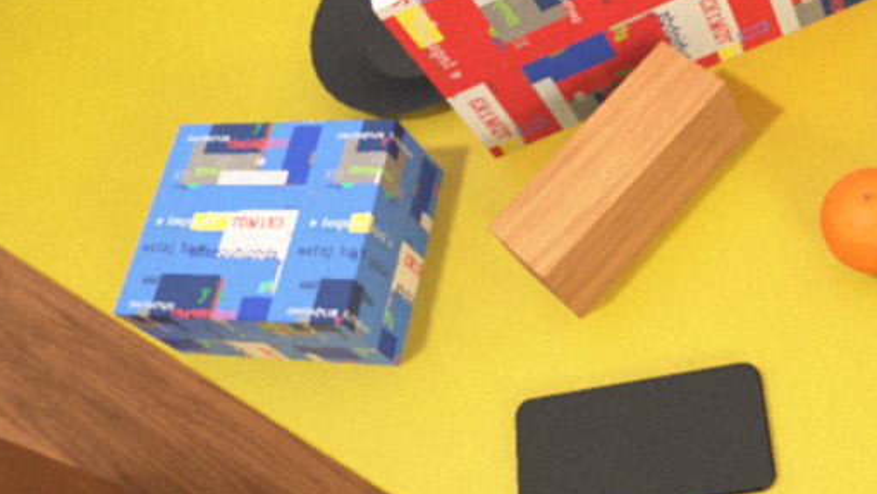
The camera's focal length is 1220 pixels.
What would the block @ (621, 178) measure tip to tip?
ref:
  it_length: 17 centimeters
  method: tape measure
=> 17 centimeters
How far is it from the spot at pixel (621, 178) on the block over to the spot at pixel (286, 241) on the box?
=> roughly 23.1 centimeters
